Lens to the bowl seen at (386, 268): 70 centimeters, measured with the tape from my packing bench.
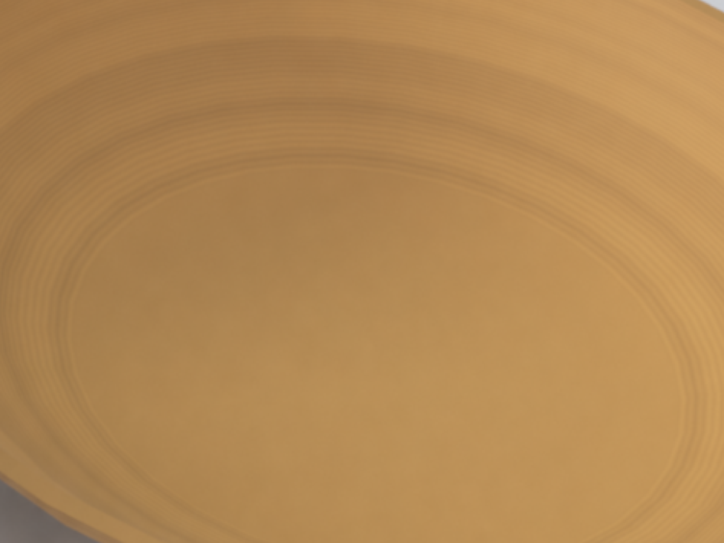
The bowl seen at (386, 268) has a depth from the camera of 70 centimeters.
